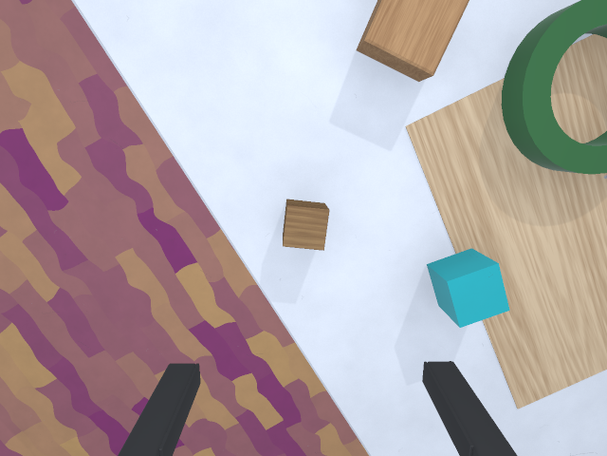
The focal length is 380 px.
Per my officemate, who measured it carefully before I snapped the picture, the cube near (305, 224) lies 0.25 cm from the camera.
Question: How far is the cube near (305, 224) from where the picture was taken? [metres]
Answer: About 0.253 metres, going by the photo. Is 0.25 cm a typo?

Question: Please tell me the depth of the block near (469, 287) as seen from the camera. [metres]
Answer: 0.26 metres

